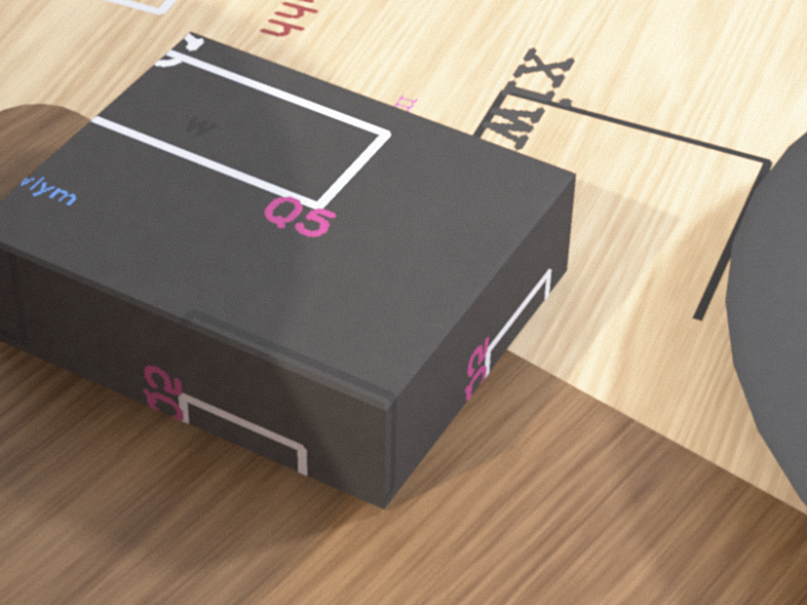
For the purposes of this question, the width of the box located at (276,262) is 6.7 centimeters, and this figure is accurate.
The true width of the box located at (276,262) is 6.7 centimeters.
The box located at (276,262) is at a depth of 27 centimeters.
